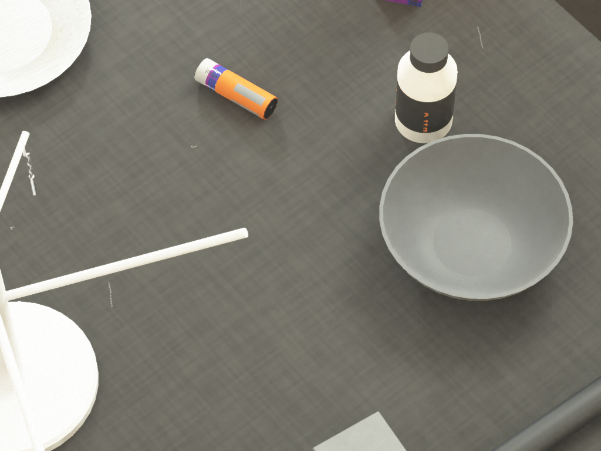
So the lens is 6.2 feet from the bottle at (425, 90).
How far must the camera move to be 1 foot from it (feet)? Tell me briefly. Going by the figure you gave, it's 5.2 feet.
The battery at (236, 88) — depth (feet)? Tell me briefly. The camera depth at the battery at (236, 88) is 6.4 feet.
